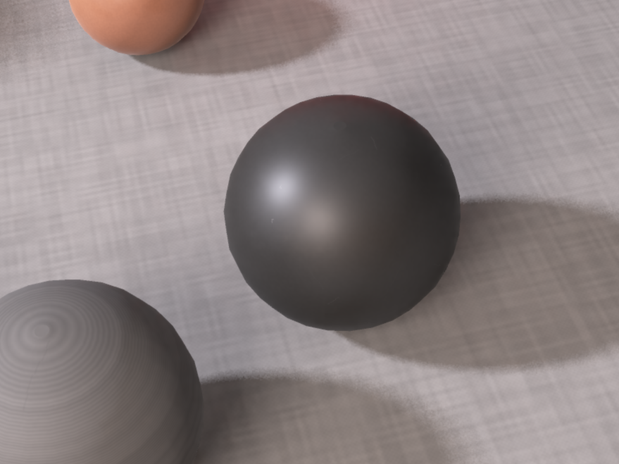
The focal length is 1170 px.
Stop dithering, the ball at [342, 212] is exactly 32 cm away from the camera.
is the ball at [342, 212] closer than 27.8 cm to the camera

no

